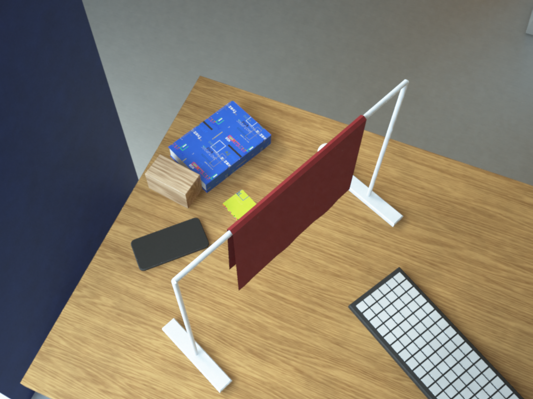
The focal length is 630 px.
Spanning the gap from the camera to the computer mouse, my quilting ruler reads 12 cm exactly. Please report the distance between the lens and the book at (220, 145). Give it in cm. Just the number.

134.4

